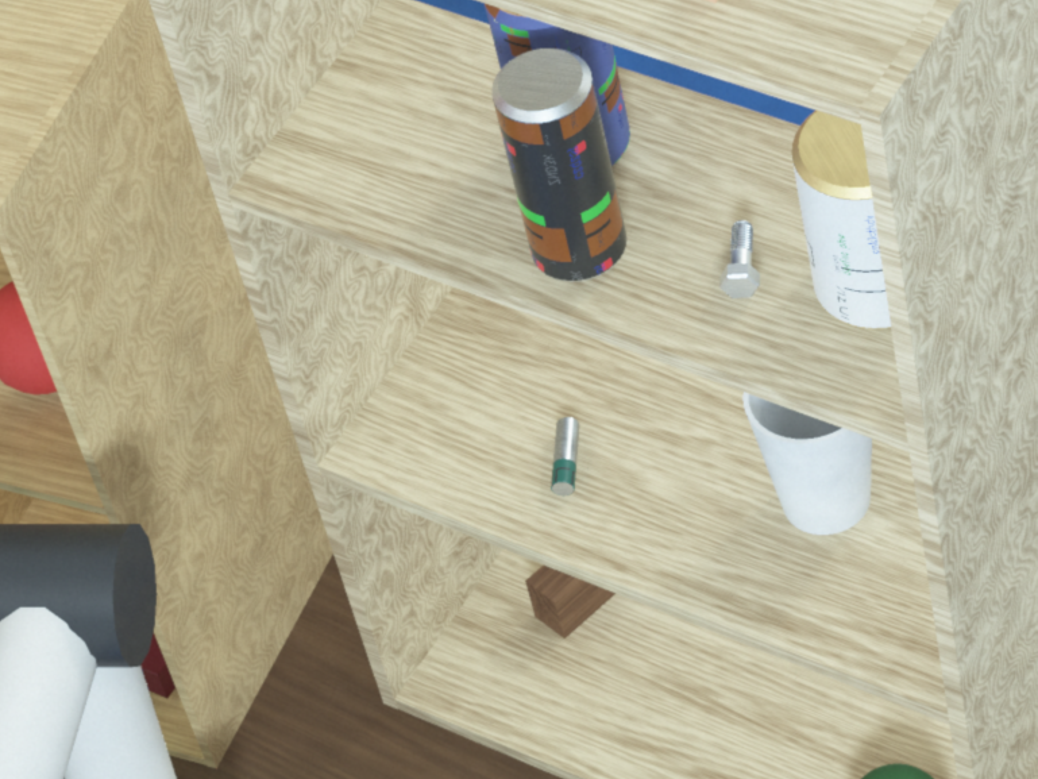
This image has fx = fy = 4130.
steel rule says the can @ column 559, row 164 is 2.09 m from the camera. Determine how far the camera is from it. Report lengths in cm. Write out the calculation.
Depth = 209.0 cm (your figure)
No estimate is needed, so the answer is 209.0 cm.
